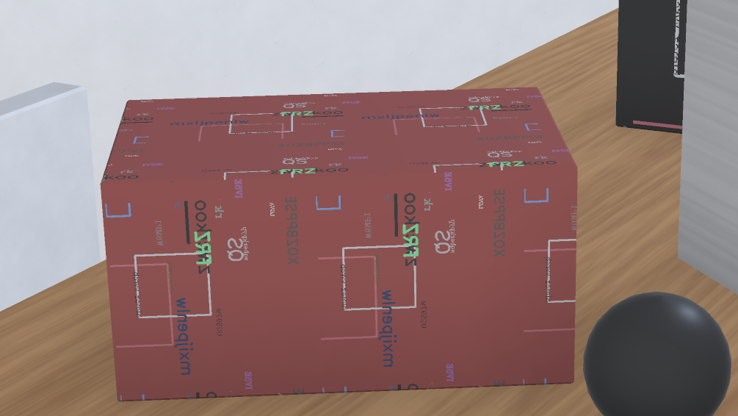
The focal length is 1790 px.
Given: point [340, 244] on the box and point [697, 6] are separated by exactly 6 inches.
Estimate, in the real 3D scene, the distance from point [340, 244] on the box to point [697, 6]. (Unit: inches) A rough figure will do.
6
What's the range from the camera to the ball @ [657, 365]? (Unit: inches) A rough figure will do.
18
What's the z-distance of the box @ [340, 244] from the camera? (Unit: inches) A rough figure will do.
19
